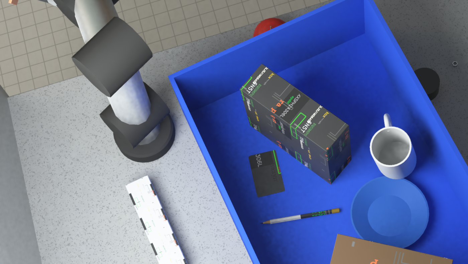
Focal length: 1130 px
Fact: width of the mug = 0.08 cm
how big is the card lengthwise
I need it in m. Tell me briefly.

0.08 m.

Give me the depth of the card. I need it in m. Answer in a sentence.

It's 2.16 m away.

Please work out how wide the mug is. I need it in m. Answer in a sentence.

Roughly 0.08 m. The 0.08 cm figure must have the wrong number or unit.

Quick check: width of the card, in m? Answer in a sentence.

It measures about 0.05 m.

